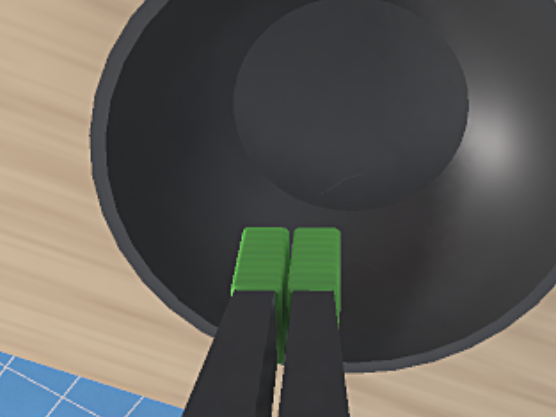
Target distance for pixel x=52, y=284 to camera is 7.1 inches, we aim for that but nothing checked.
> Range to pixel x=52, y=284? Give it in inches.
Somewhere near 9.4 inches.
